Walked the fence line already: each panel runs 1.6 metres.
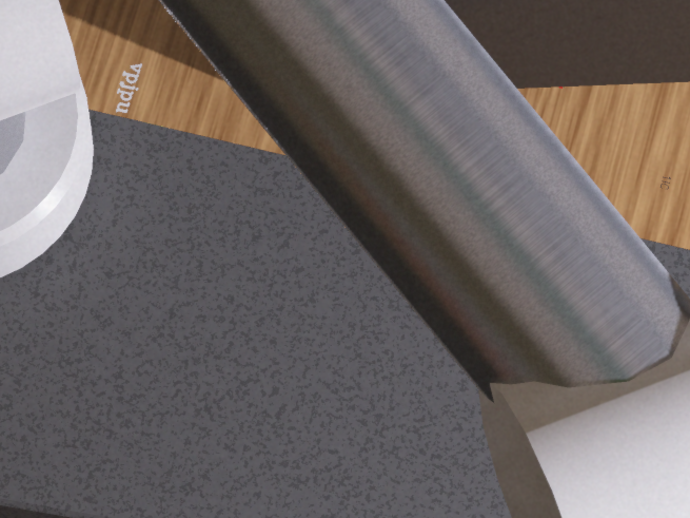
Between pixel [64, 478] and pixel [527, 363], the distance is 0.4 metres.
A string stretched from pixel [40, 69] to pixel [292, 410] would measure 0.18 metres.
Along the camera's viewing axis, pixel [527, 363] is 1.26 metres out.
